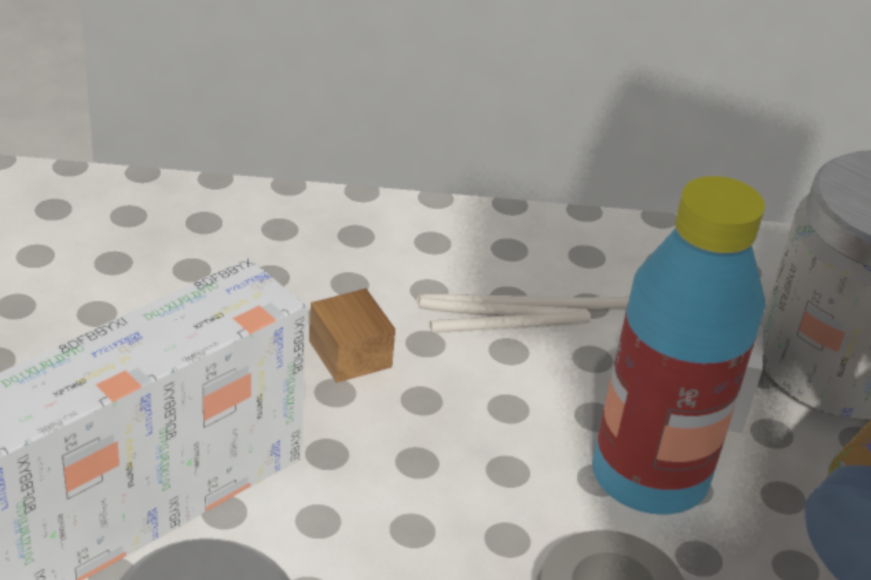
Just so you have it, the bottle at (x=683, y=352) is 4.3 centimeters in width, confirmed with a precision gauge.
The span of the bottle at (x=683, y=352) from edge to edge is 4.3 centimeters.
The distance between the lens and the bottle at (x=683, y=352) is 50.1 centimeters.
